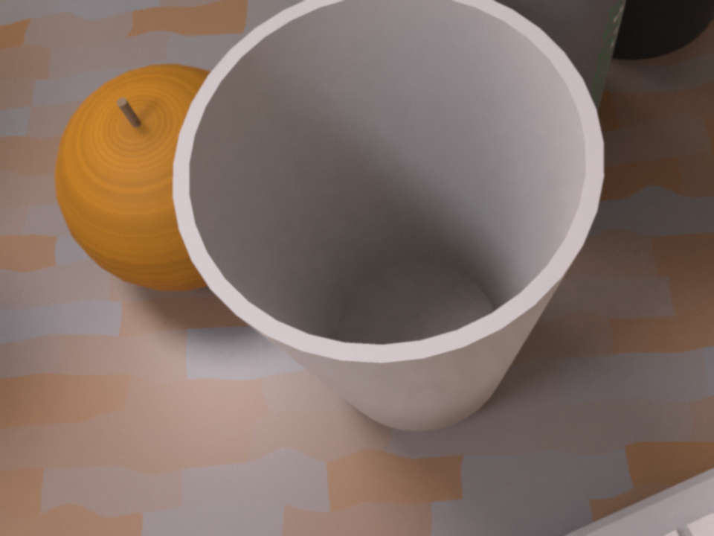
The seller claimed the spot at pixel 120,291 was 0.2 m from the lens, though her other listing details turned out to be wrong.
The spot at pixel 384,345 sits 0.137 m from the camera.
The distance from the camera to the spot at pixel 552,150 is 0.167 m.
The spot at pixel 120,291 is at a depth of 0.271 m.
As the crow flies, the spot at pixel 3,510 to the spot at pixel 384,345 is 0.165 m.
